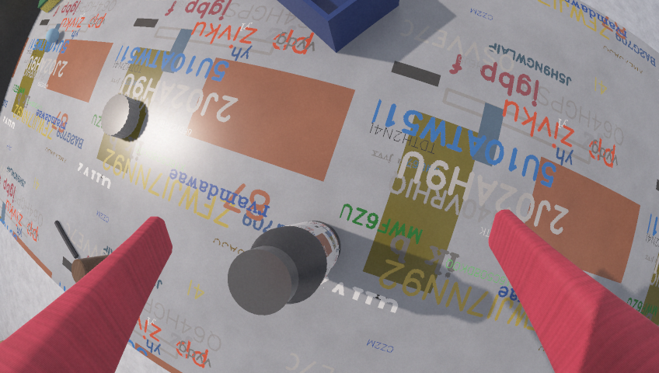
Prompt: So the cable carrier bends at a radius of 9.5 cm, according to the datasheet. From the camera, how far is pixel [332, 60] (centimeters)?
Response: About 27.2 cm.

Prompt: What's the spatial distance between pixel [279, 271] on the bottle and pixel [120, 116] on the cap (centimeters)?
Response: About 28 cm.

